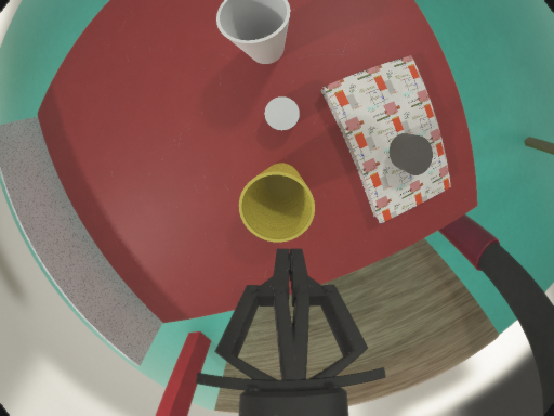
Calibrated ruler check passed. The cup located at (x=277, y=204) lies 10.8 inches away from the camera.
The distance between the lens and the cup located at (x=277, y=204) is 10.8 inches.
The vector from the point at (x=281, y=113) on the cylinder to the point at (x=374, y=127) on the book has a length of 4.5 inches.
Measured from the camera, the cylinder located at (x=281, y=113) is 8.7 inches away.
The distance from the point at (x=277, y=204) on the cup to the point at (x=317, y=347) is 19.6 inches.
